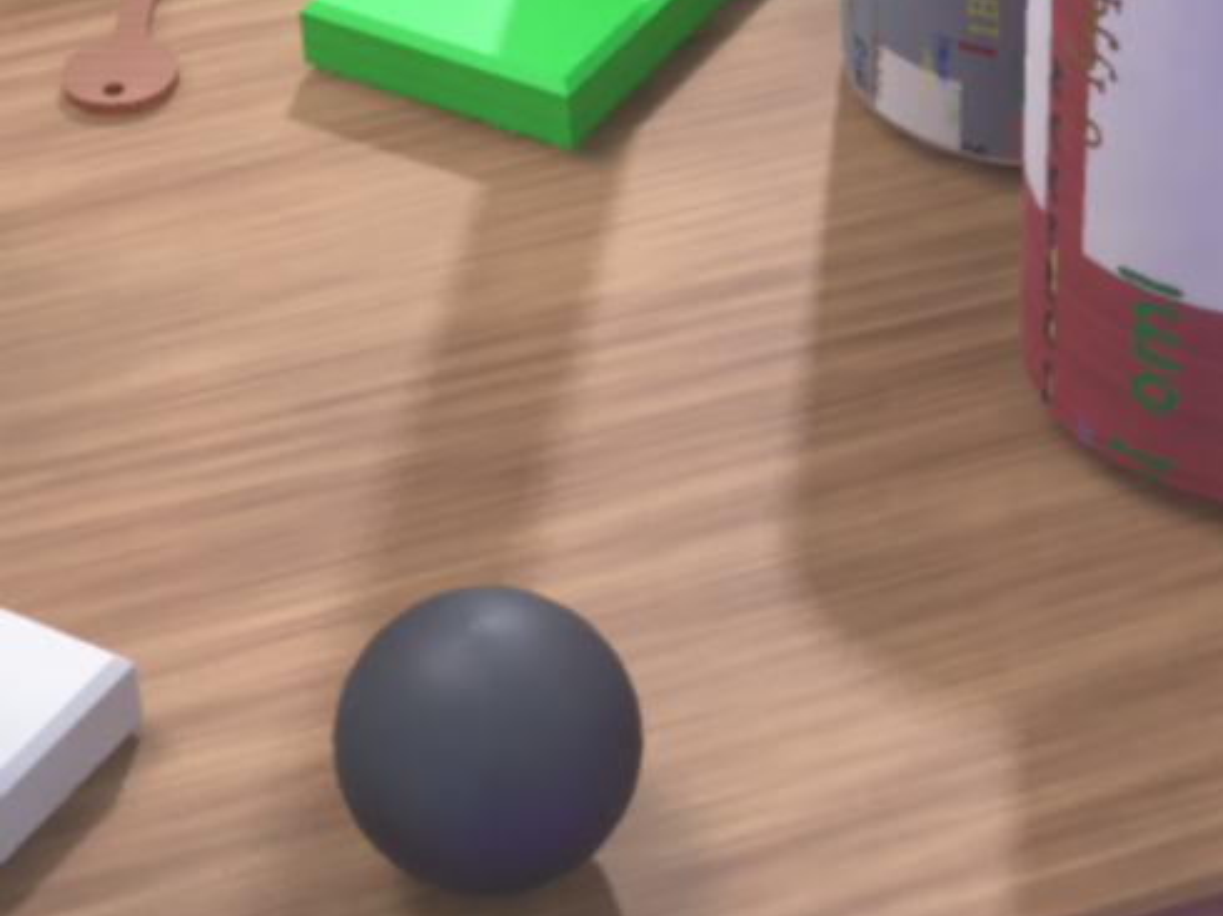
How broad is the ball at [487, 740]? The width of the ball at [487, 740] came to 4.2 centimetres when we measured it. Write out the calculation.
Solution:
Actual span = 4.2 cm (from the question)
No estimate is needed, so the answer is 4.2 cm.
